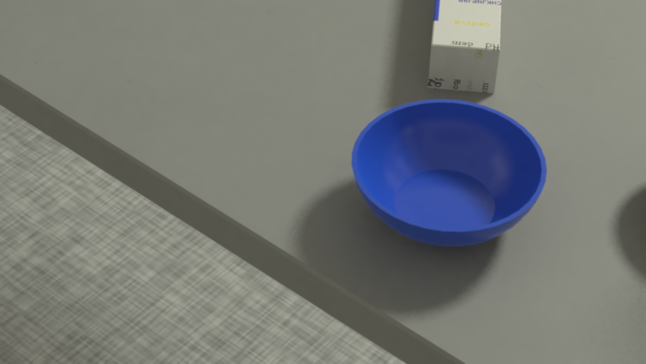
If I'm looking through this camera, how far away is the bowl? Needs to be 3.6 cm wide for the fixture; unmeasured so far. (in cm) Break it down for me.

Actual span ≈ 11.4 cm
Endpoints: (352, 168), (545, 177)
Span in pixels = sqrt((545 - 352)^2 + (177 - 168)^2) = 193 px
Focal length ≈ 1430 px
Distance = focal length * actual span / span in pixels = 1430 * 11.4 / 193 = 84.5 cm
